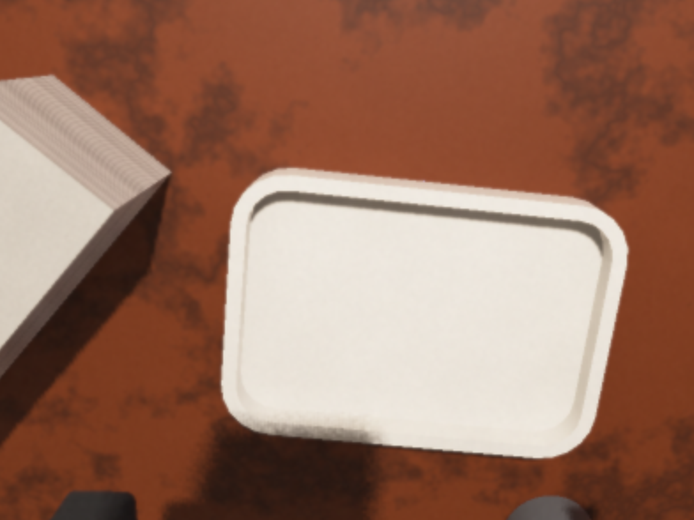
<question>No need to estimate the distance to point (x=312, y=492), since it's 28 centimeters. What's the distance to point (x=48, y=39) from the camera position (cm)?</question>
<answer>about 23.3 cm</answer>
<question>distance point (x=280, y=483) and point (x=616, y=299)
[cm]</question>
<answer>about 14.2 cm</answer>
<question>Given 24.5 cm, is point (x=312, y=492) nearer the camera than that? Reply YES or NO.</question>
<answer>NO</answer>
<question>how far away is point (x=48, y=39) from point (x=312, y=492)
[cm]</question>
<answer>about 18.6 cm</answer>
